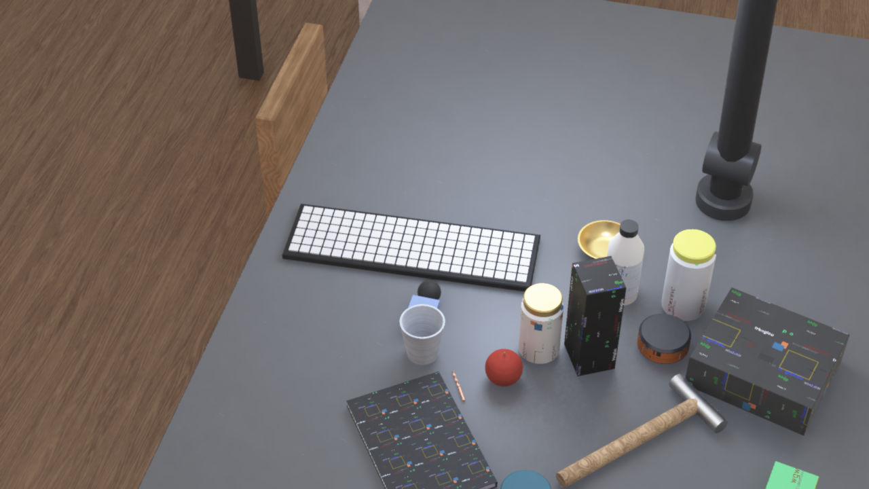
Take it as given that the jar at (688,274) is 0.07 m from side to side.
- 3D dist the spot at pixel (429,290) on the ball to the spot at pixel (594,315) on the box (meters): 0.3
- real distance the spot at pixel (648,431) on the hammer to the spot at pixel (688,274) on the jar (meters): 0.26
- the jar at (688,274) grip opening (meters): 0.07
